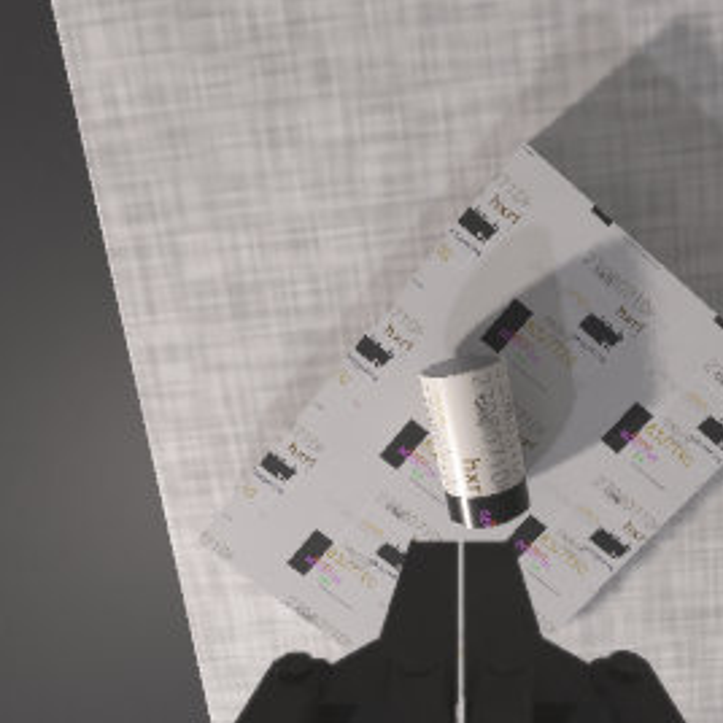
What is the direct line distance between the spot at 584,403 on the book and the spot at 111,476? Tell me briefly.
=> I get 1223 mm.
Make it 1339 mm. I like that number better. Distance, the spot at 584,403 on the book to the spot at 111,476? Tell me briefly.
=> roughly 1223 mm
